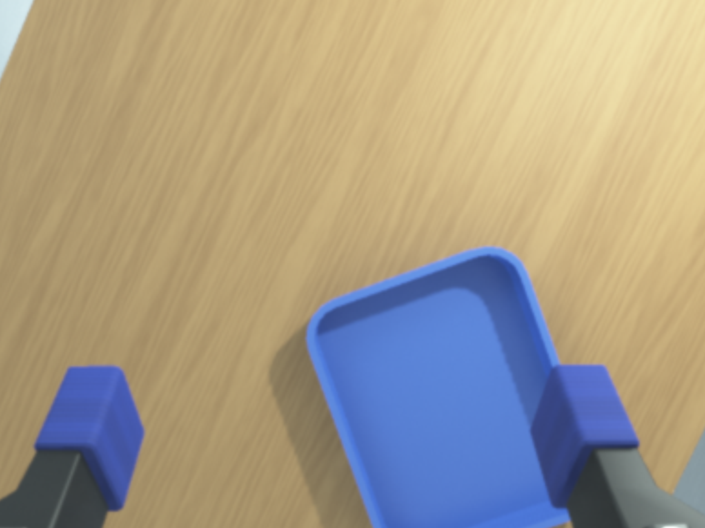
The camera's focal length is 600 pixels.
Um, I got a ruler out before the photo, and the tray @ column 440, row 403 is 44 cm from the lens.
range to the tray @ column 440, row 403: 44 cm.
